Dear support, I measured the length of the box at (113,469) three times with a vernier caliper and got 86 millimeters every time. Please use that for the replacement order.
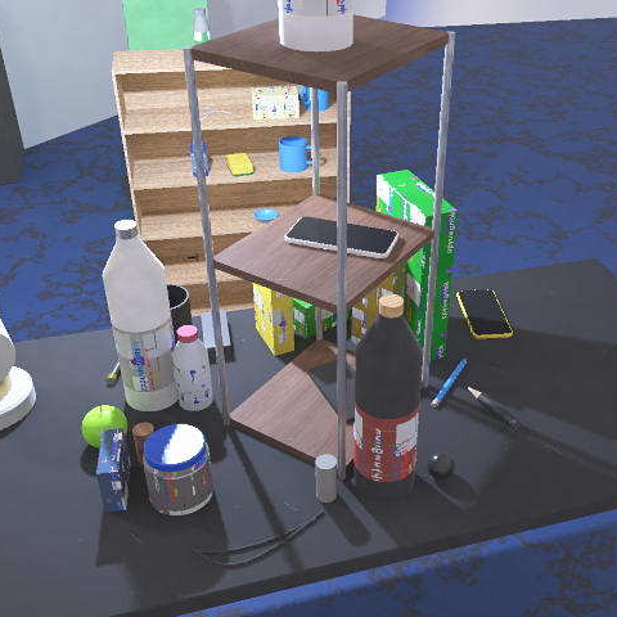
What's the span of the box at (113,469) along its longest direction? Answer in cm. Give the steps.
Actual span ≈ 8.6 cm (your figure)
So the length is 8.6 cm.
